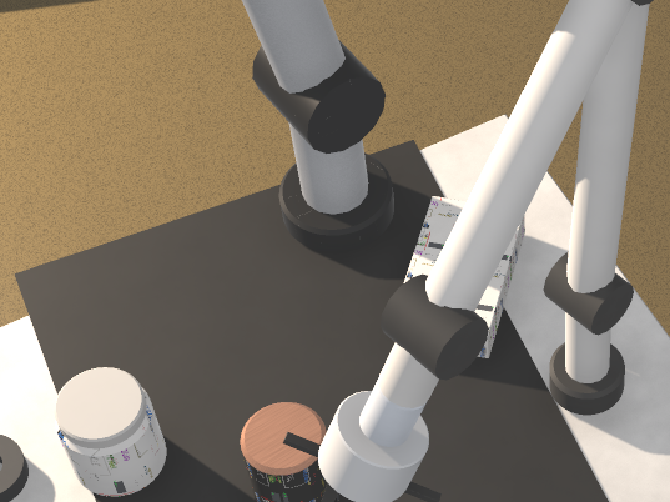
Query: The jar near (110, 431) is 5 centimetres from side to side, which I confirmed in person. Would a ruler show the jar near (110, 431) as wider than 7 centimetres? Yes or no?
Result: No
